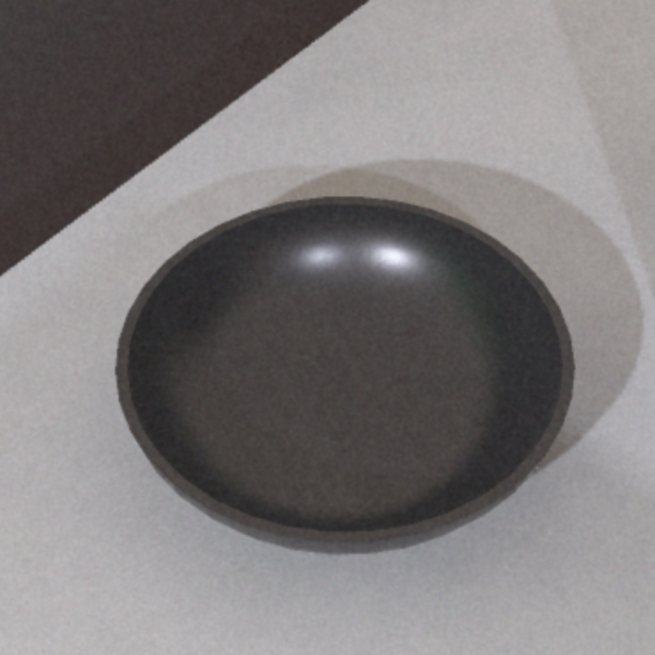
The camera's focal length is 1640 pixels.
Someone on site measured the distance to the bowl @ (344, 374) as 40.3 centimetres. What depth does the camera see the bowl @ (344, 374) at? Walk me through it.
Depth ≈ 40.3 cm (your figure)
So the depth is 40.3 cm.
